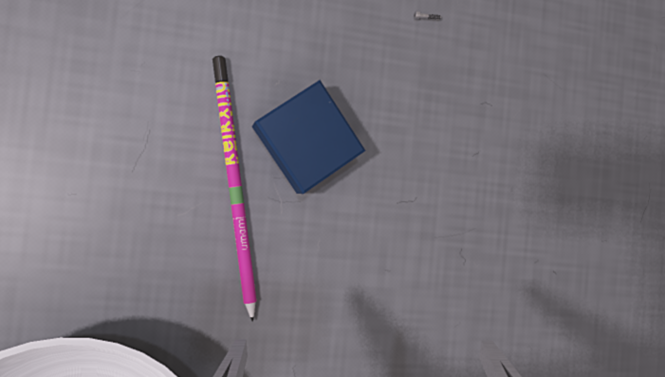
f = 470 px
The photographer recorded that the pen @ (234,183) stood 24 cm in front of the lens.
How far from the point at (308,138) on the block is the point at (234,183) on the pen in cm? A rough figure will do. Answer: 5
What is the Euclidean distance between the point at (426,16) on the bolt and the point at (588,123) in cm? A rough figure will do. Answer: 13
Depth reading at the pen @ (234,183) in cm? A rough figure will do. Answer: 24
